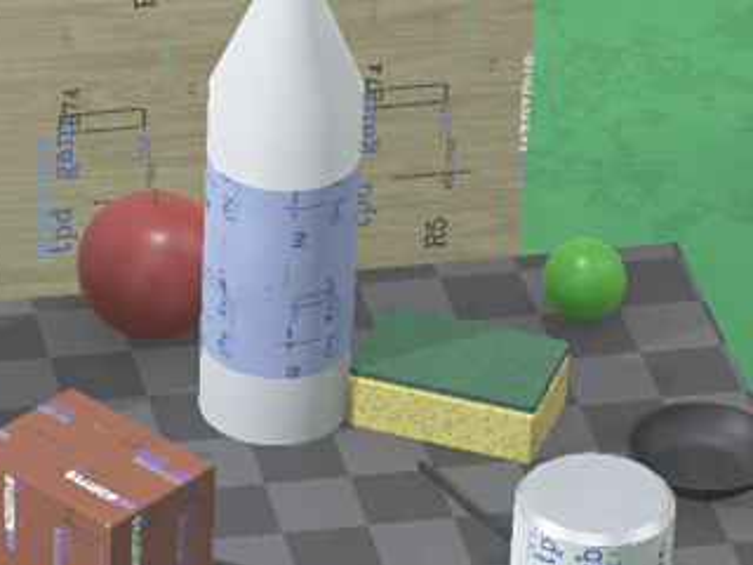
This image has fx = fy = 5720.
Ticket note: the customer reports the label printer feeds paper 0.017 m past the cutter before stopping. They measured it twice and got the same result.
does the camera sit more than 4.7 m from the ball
No.
